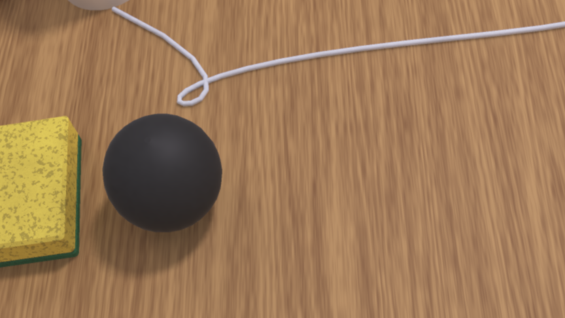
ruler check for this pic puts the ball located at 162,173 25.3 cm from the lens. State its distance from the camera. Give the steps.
Distance = 25.3 cm (your figure)
There's nothing to calculate: the depth is 25.3 cm.
